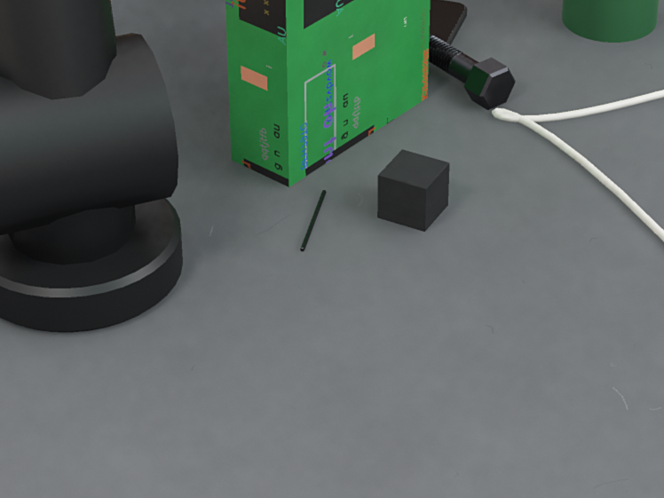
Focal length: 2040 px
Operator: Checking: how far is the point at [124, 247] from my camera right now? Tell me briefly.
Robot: The range from the camera to the point at [124, 247] is 1.32 m.
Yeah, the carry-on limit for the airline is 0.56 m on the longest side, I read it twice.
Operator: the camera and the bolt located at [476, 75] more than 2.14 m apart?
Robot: no
